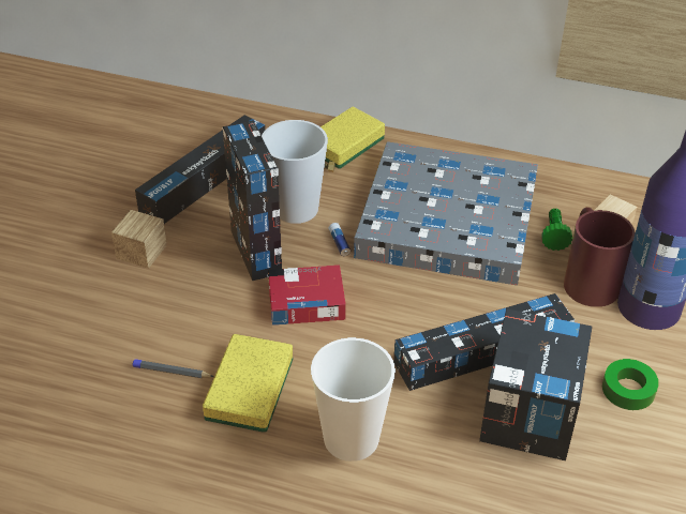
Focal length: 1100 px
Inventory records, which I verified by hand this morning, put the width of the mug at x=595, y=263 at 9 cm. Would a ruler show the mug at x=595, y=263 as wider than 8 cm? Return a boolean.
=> true
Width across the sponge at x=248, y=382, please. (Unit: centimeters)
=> 10
